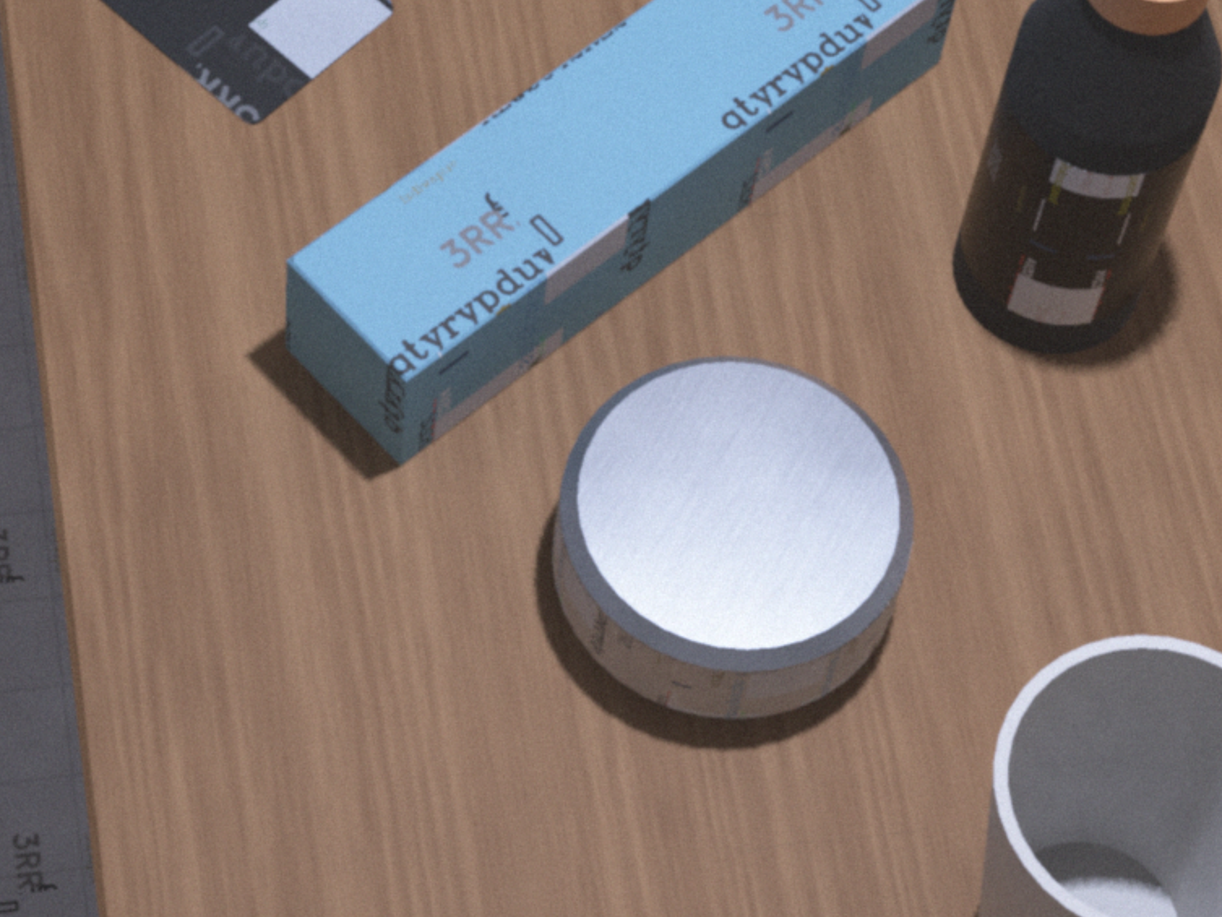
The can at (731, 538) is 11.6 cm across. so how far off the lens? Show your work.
Real size: about 11.6 cm (from the question)
Edge pixels: (560, 495), (901, 580)
Size in pixels = sqrt((901 - 560)^2 + (580 - 495)^2) = 351 px
Focal length: about 3810 px
Depth = focal length * real size / size in pixels = 3810 * 11.6 / 351 = 125.9 cm
